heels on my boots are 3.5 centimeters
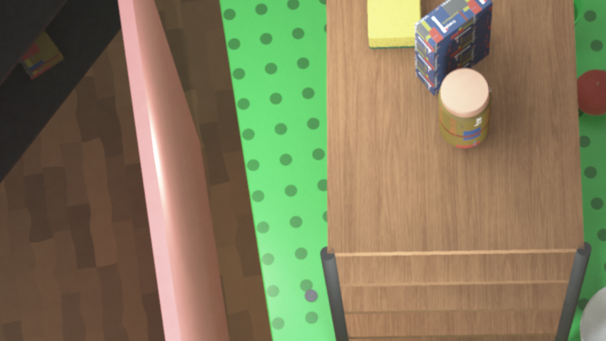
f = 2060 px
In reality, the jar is 6 centimeters wide.
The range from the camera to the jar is 248 centimeters.
